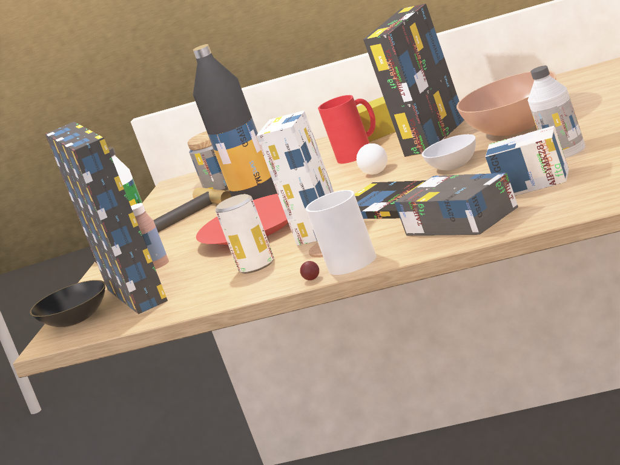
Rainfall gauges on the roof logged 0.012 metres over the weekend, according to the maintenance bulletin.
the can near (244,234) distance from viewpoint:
3.8 metres
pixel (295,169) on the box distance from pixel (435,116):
0.4 metres
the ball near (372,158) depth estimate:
4.1 metres
